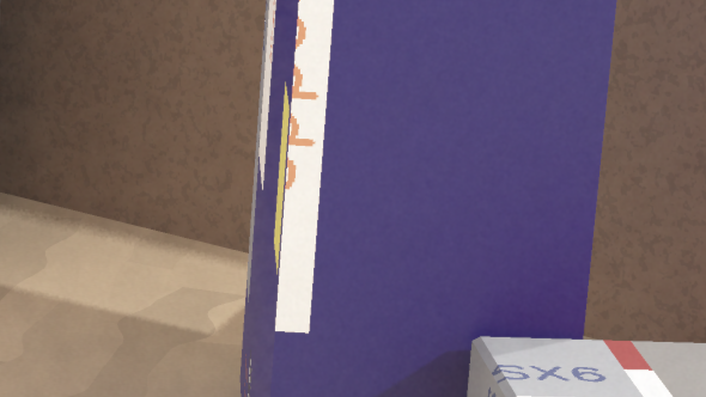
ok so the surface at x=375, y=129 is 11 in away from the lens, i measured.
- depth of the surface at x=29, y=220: 16 in.
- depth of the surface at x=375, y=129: 11 in.
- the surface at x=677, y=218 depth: 15 in.
